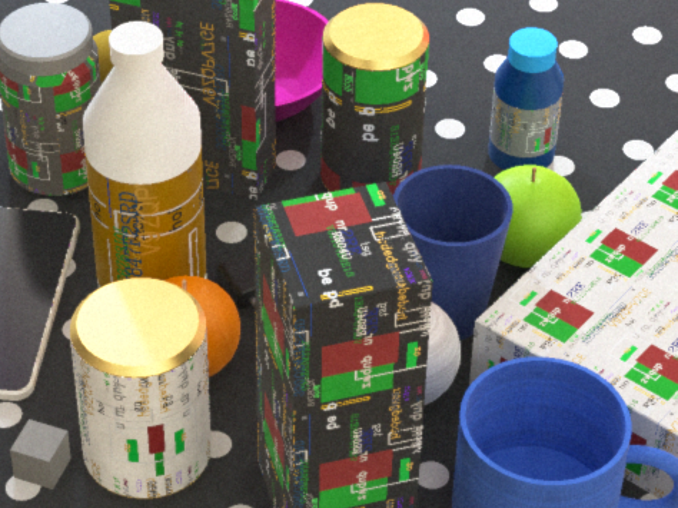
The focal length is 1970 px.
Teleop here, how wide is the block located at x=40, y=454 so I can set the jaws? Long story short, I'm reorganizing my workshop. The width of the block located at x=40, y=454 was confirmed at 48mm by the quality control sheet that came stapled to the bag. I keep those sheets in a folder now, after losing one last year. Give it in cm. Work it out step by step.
Actual size = 4.8 cm (your figure)
There's nothing to calculate: the width is 4.8 cm.
